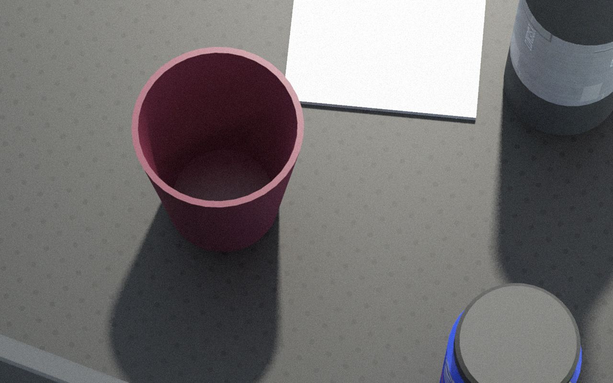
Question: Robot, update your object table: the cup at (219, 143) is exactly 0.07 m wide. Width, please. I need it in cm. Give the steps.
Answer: Real span ≈ 7.0 cm (your figure)
There's nothing to calculate: the width is 7.0 cm.
